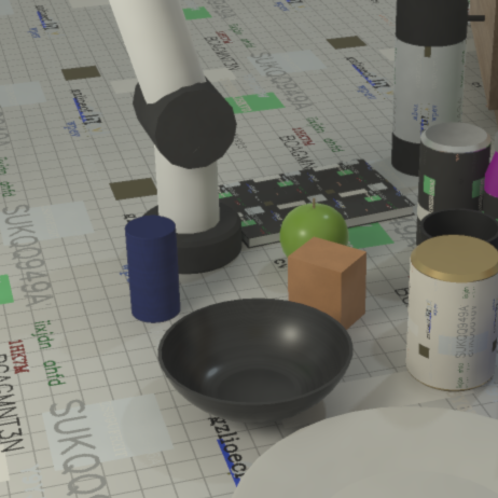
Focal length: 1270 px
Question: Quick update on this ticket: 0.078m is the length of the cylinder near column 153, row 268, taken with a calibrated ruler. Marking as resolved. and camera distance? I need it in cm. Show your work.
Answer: Real span ≈ 7.8 cm (given)
Opposite edges: (149, 215), (155, 322)
Span in the image = √((155 - 149)² + (322 - 215)²) = 107 px
Distance from the camera = focal length · real span / span in the image = 1270 · 7.8 / 107 = 92.6 cm
